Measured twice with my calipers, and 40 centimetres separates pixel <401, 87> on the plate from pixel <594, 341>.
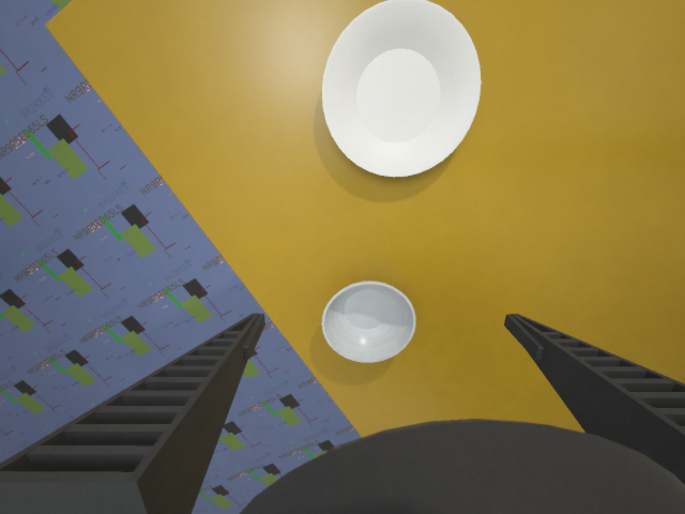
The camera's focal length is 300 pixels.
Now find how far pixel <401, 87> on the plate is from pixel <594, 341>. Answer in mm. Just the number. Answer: 400
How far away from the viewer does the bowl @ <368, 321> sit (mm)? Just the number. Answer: 375
